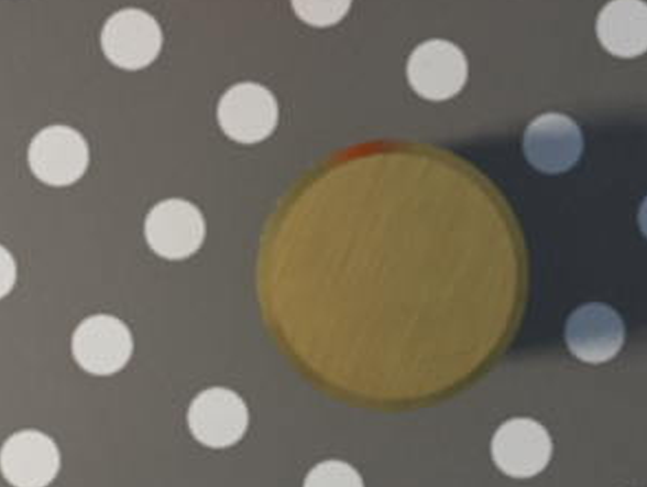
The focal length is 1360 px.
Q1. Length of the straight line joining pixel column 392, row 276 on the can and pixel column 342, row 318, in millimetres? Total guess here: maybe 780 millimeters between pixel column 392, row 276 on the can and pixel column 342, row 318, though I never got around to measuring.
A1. 18 millimeters

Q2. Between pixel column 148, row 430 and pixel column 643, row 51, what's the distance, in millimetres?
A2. 218 millimeters

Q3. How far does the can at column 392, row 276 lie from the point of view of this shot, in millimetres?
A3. 364 millimeters

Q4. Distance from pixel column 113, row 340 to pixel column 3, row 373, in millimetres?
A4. 40 millimeters

